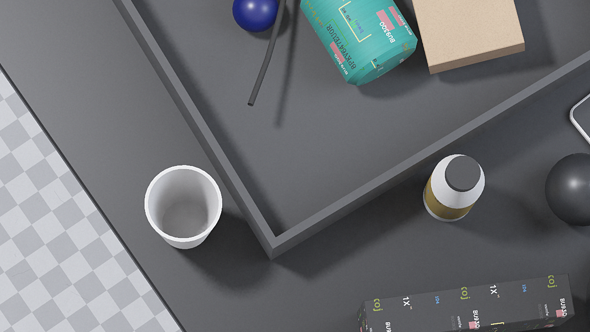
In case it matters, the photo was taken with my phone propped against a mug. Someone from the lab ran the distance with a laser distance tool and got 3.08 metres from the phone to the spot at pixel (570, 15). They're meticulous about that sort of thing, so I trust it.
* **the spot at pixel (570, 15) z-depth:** 3.08 metres
